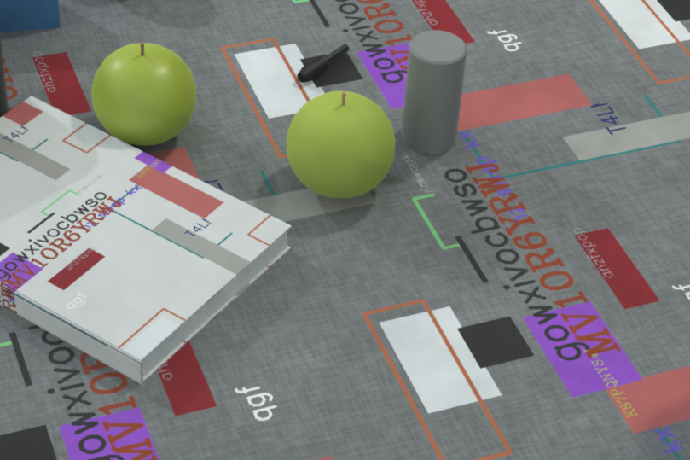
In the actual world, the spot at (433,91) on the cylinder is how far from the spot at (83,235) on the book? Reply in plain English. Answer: The spot at (433,91) on the cylinder and the spot at (83,235) on the book are 26.6 centimeters apart.
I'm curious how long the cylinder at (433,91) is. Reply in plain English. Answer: The span of the cylinder at (433,91) along its longest direction is 8.9 centimeters.
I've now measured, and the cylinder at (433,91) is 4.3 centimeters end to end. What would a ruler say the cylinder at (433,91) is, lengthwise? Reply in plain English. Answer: The true length of the cylinder at (433,91), not its pixel size, is 4.3 centimeters.
